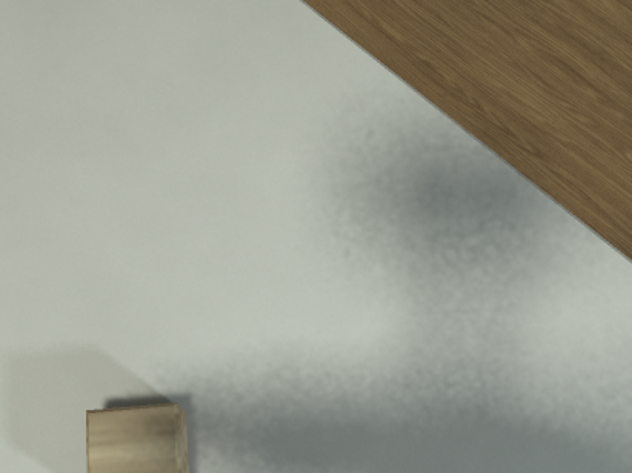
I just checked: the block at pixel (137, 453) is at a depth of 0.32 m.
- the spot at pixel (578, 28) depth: 1.235 m
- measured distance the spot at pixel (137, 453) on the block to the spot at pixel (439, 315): 0.124 m
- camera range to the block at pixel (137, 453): 0.32 m
